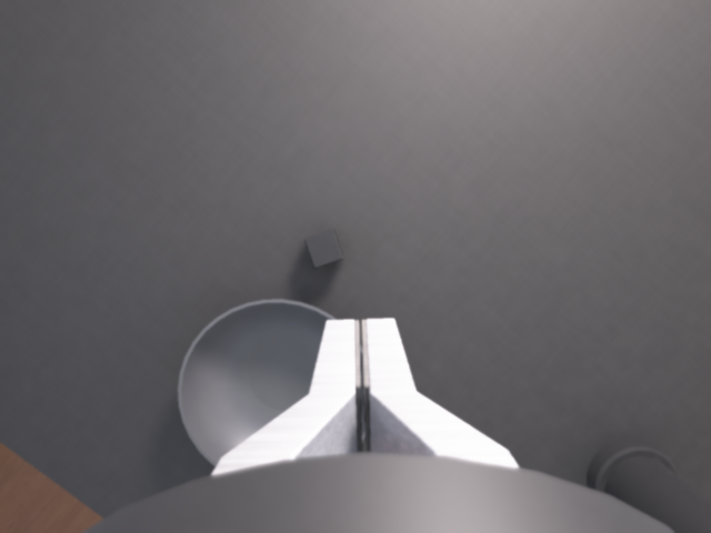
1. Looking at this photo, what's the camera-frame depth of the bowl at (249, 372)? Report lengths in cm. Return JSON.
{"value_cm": 45.1}
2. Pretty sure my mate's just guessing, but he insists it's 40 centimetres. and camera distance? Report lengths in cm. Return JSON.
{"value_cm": 45.1}
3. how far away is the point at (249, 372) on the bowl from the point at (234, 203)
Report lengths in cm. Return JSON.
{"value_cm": 17.6}
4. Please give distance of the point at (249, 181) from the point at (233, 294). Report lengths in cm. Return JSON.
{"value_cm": 11.7}
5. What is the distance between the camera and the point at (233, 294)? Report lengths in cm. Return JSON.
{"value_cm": 44.6}
